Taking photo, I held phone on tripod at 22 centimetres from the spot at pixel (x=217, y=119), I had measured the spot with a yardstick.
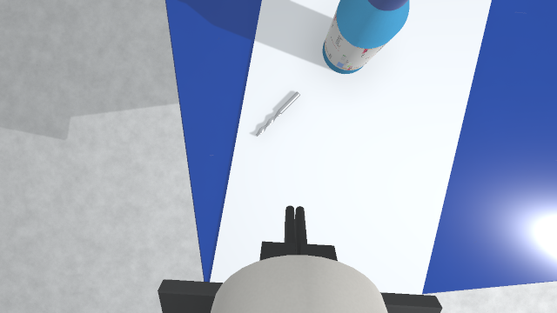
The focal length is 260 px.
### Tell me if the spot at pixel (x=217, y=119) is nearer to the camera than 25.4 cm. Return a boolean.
True

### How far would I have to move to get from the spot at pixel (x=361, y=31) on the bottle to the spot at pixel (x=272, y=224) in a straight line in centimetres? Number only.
15.7

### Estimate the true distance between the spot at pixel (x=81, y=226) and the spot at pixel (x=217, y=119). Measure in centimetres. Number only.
102.4

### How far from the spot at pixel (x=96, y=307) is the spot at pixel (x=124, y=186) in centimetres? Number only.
46.5

